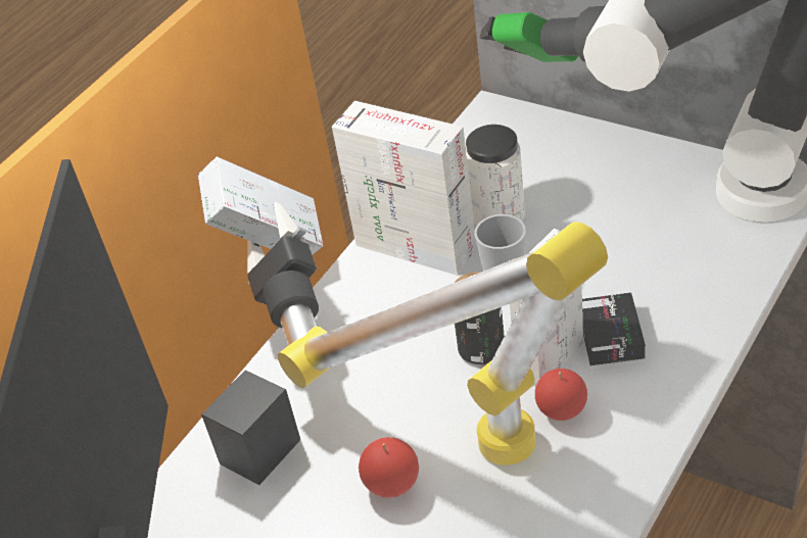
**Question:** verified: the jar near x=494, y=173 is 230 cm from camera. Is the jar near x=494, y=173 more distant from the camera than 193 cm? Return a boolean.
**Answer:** true

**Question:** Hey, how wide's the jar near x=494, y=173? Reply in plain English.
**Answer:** 9 cm

